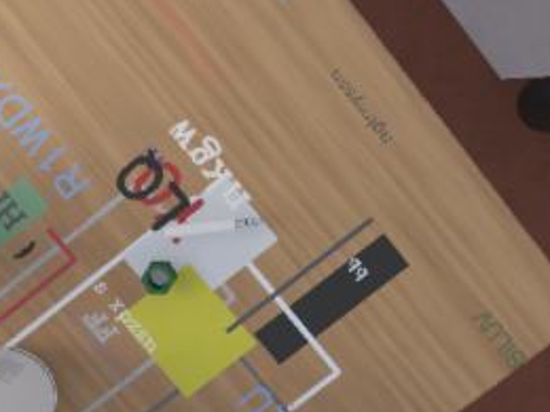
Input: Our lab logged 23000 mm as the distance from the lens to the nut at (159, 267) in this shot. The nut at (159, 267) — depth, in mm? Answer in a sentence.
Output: I think there's been a mix-up: it looks like 349 mm, not 23000 mm.
